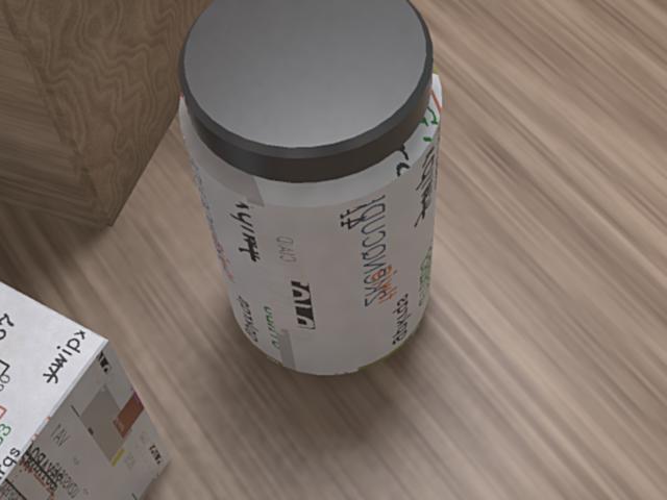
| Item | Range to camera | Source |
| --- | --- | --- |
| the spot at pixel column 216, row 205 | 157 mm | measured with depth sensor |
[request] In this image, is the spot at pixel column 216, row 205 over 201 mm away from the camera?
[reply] no
